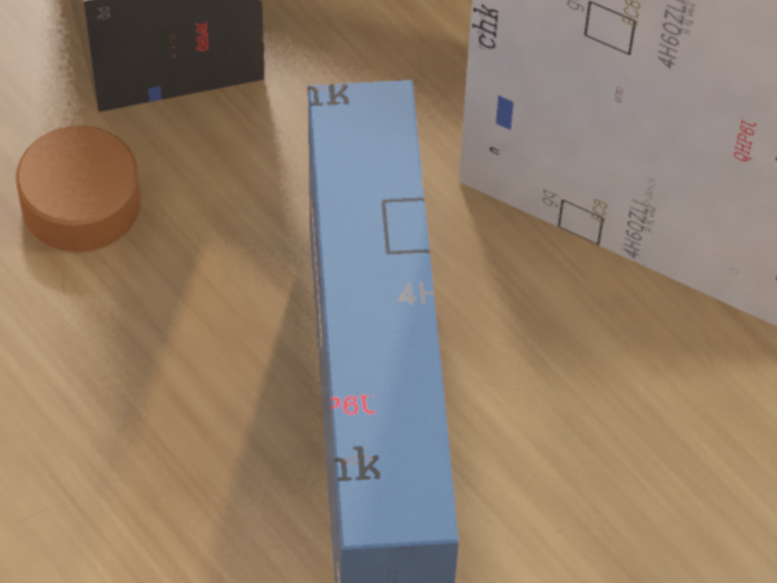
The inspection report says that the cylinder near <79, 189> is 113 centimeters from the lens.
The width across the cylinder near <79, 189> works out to 5 centimeters.
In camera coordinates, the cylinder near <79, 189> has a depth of 113 centimeters.
